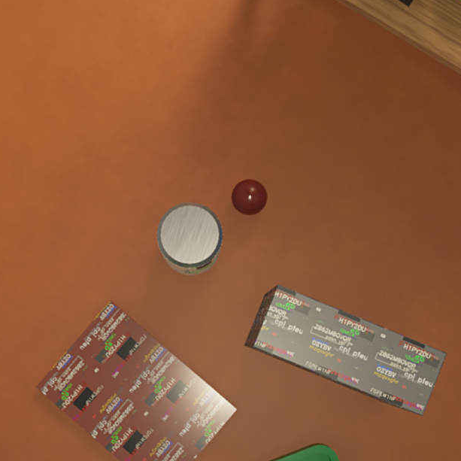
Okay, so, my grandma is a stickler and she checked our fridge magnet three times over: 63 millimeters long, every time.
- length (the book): 182 millimeters
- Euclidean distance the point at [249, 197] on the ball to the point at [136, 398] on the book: 252 millimeters
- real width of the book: 125 millimeters
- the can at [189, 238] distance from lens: 1006 millimeters
